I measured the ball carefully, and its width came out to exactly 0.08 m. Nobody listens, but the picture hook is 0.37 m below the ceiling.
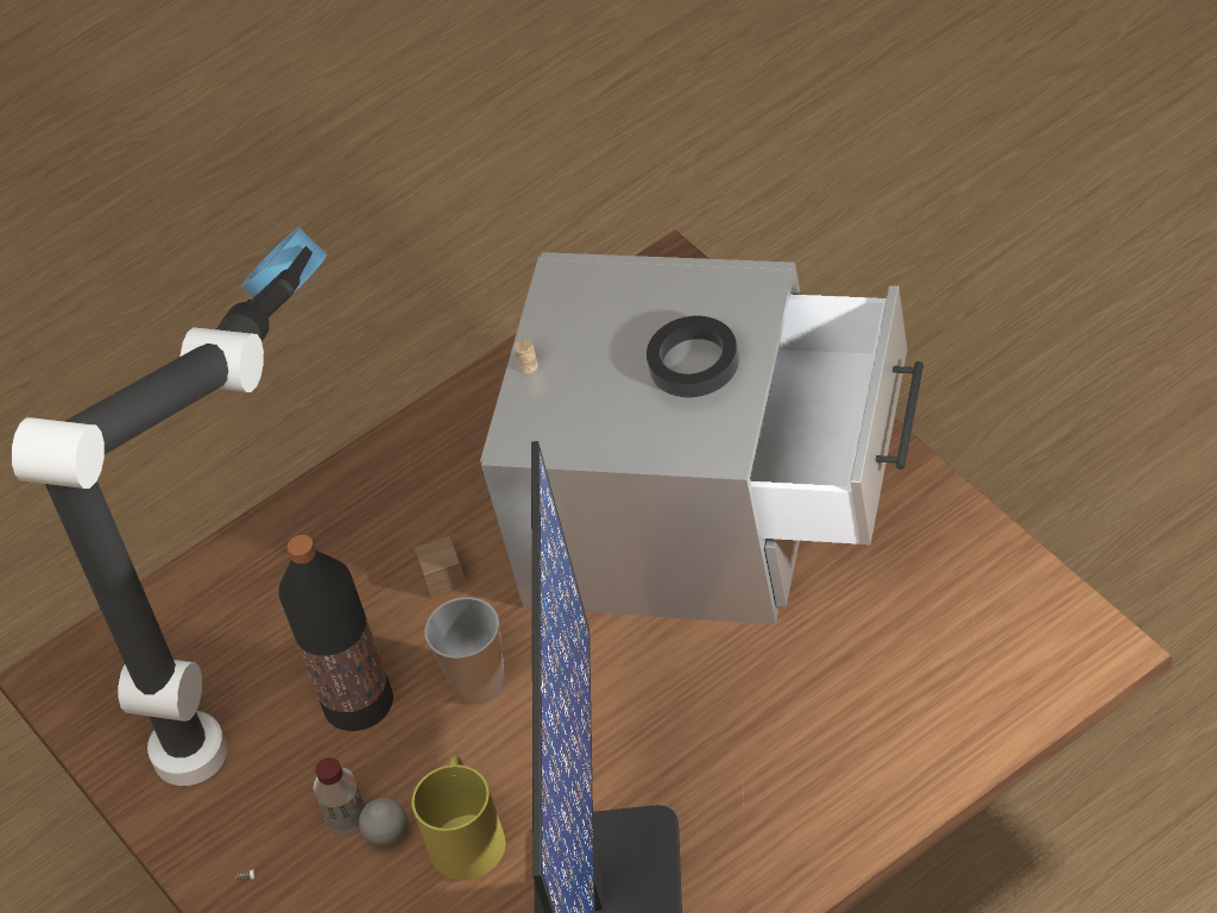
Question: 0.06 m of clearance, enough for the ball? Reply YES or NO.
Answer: NO

